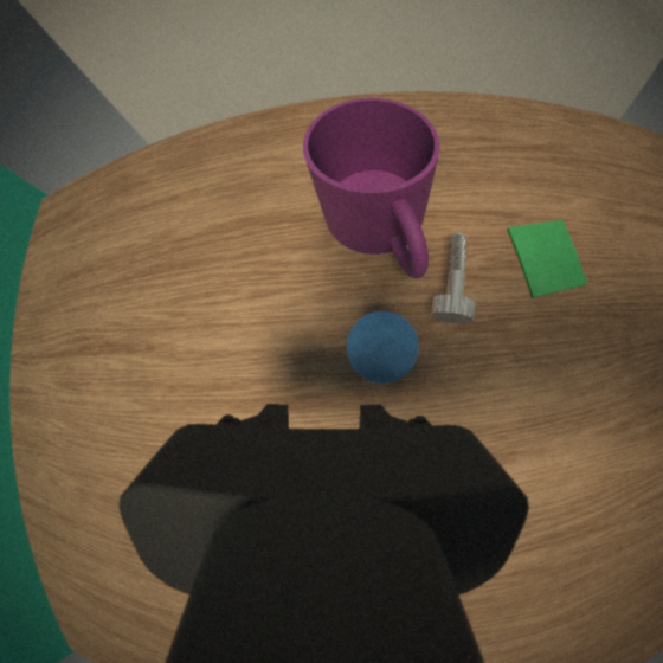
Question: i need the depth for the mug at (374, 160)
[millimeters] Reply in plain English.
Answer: Somewhere near 224 mm.

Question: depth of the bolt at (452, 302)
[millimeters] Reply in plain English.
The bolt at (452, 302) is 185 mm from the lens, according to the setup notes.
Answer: 185 mm, as you mentioned.

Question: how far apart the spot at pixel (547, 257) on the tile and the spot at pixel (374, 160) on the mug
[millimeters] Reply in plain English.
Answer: Straight line: 153 mm.

